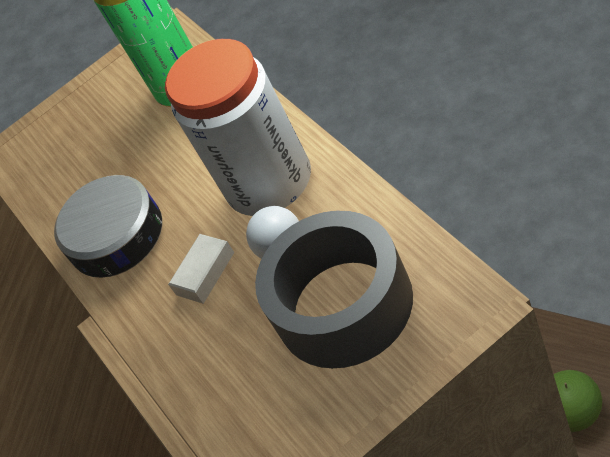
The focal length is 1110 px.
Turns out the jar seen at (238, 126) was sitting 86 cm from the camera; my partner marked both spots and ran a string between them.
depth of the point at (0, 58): 404 cm
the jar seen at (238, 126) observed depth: 86 cm
